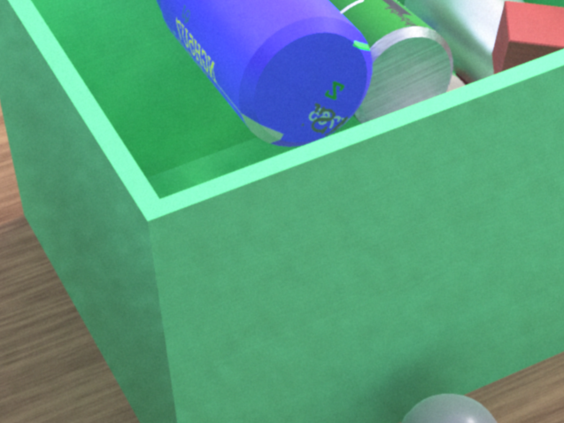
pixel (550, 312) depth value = 98 cm
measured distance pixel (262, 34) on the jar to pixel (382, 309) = 15 cm
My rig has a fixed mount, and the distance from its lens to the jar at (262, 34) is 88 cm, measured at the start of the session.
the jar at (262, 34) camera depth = 88 cm
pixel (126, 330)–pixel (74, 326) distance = 12 cm
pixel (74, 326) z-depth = 102 cm
